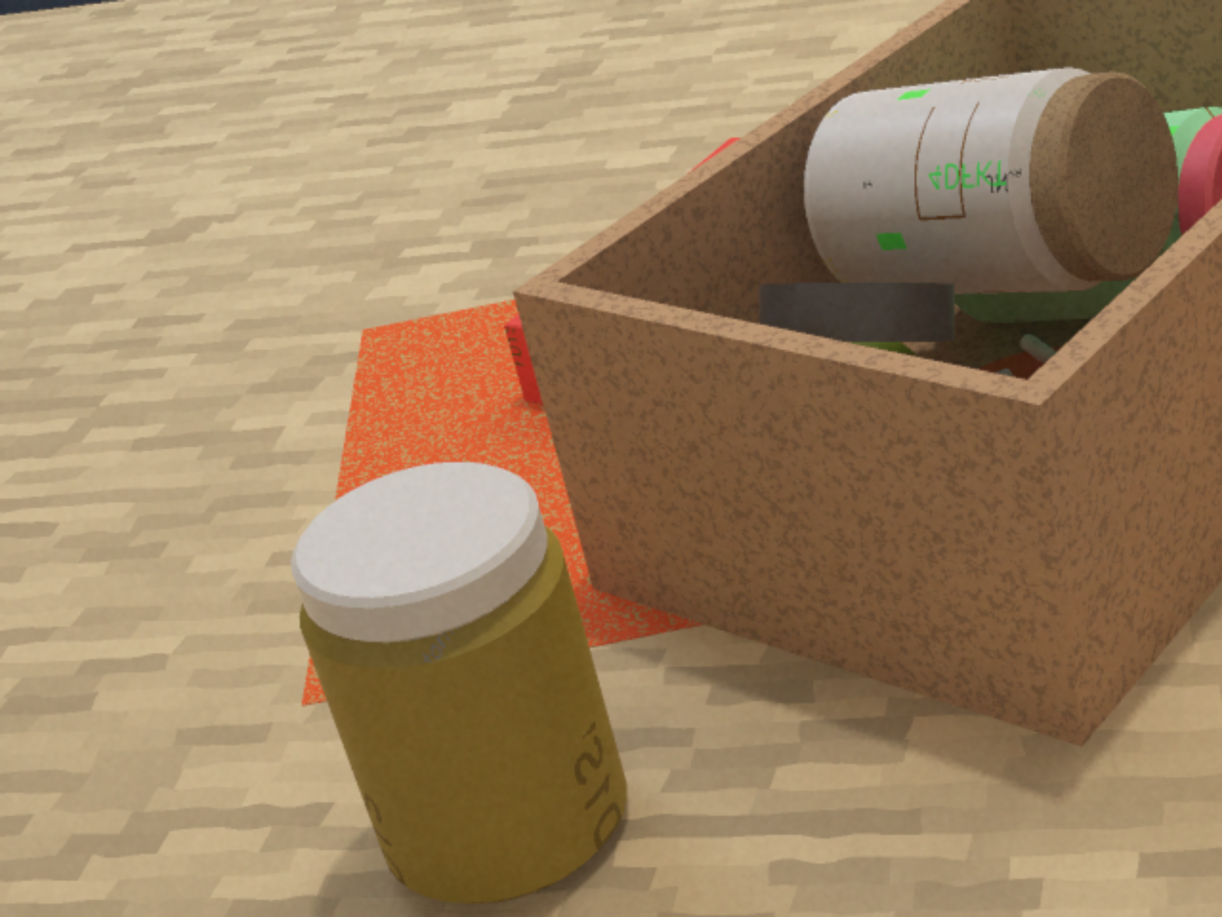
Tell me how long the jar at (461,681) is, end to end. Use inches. 5 inches.
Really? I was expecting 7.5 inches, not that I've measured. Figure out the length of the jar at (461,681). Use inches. 5 inches.
